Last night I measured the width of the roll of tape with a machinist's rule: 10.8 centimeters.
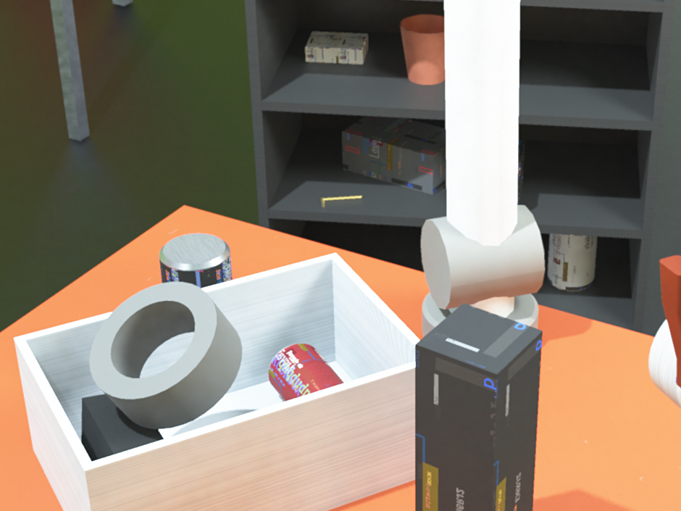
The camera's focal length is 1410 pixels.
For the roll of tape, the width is 10.8 centimeters.
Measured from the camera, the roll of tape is 116.7 centimeters away.
